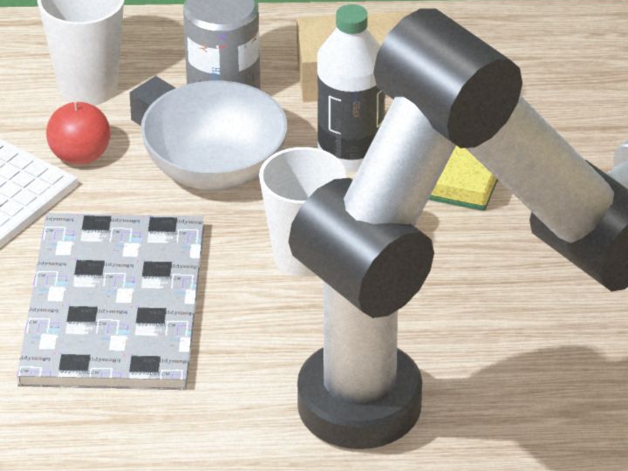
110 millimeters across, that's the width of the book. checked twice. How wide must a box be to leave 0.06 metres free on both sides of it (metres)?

0.23 metres

